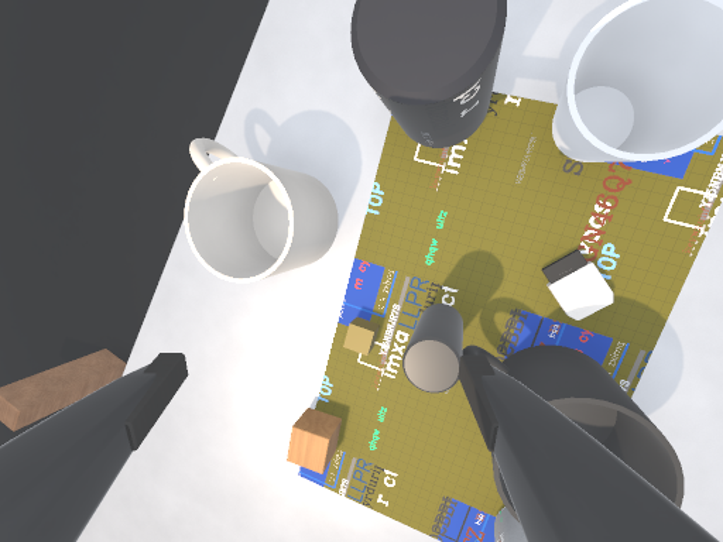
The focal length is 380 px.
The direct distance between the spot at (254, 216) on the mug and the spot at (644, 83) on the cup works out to 28.3 centimetres.
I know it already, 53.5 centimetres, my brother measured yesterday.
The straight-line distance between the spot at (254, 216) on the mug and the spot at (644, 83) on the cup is 53.5 centimetres.
